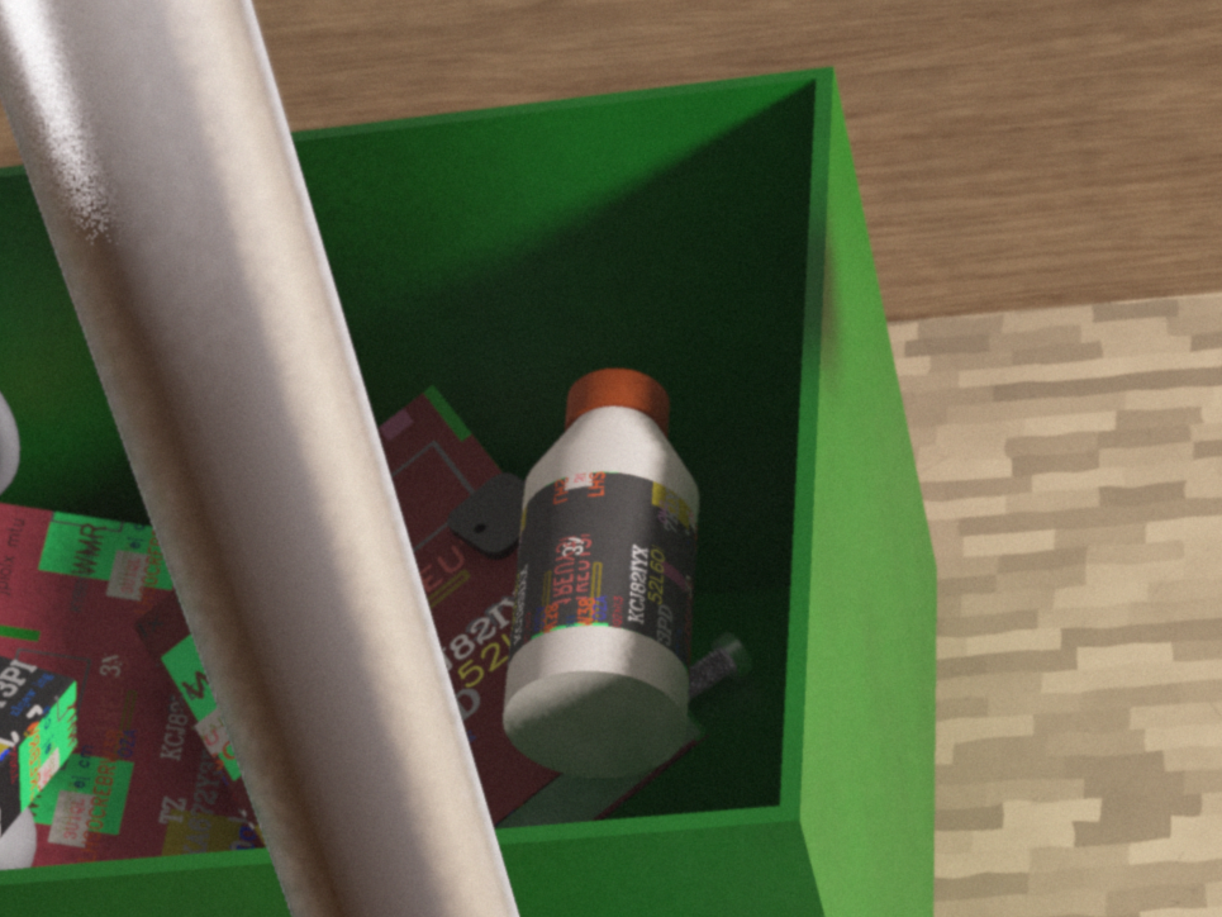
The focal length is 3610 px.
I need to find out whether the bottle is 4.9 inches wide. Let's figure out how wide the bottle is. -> 2 inches
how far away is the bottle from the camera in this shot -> 38.9 inches
